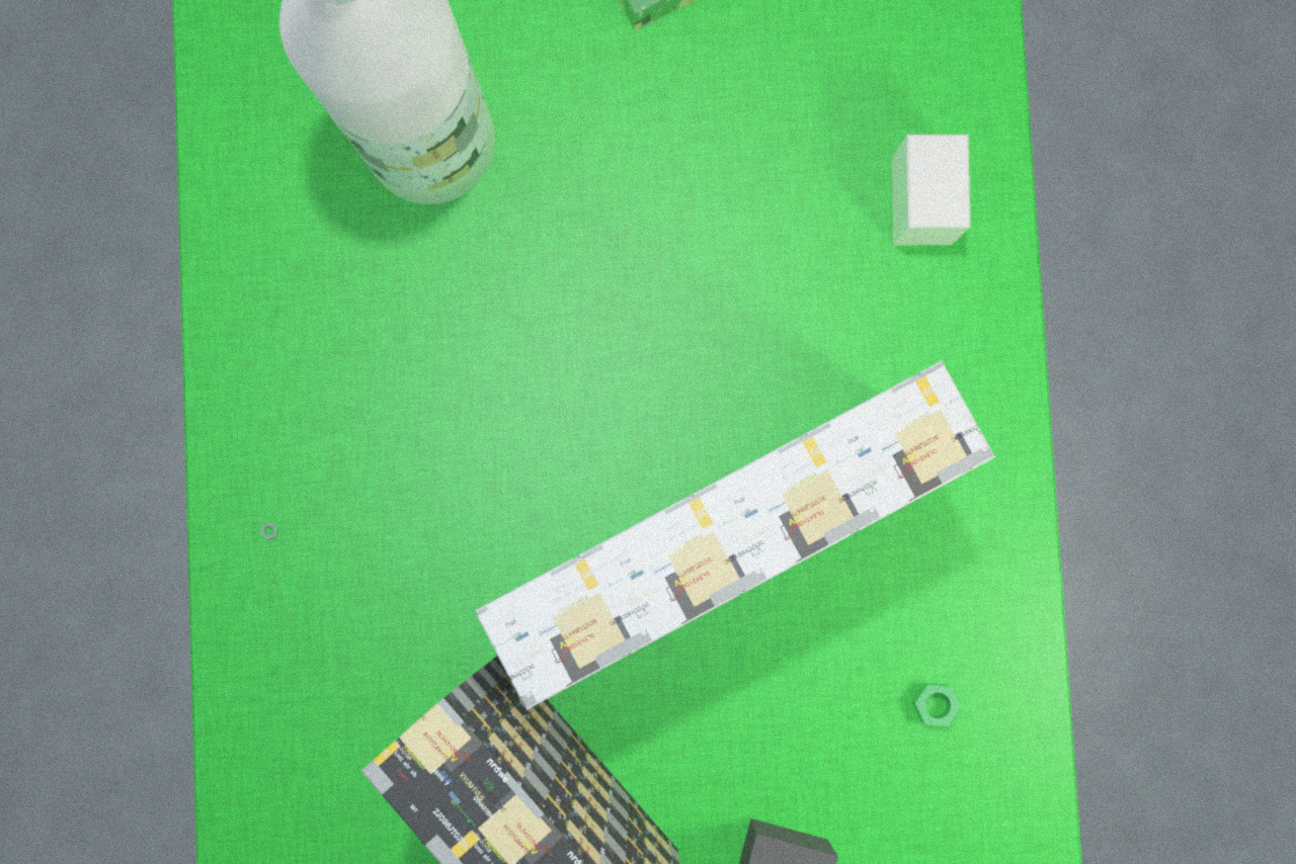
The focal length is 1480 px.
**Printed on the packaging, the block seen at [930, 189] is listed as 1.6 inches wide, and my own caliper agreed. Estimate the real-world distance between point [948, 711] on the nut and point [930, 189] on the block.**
about 10.3 inches

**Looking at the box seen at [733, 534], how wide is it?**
about 1.8 inches

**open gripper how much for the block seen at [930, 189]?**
1.6 inches

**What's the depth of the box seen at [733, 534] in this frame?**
about 23.9 inches

